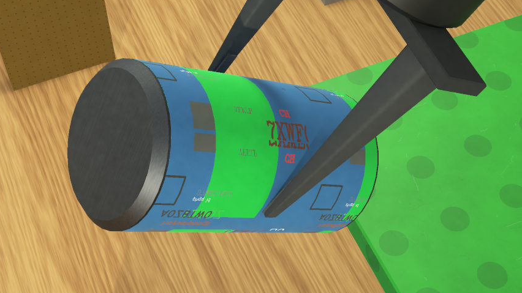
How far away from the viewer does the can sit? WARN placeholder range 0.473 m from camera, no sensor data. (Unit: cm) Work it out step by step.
Physical size ≈ 6.3 cm
Edges: (222, 232), (223, 73)
Apparent size = √((223 - 222)² + (232 - 73)²) = 159 px
Focal length ≈ 920 px
Depth = focal length × physical size / apparent size = 920 × 6.3 / 159 = 36.5 cm
